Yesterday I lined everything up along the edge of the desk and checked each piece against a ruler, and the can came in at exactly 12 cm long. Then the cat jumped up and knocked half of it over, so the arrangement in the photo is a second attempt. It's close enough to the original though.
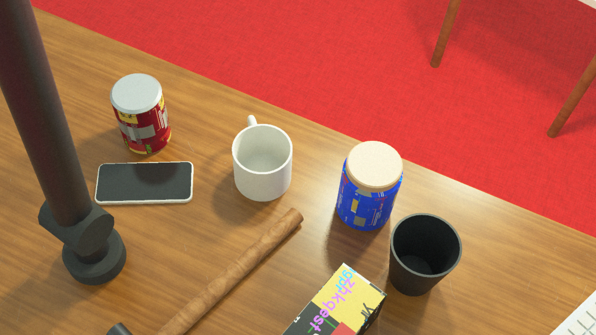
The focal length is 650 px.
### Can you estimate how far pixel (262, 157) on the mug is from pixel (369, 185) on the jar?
about 21.1 cm

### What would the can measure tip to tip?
12 cm

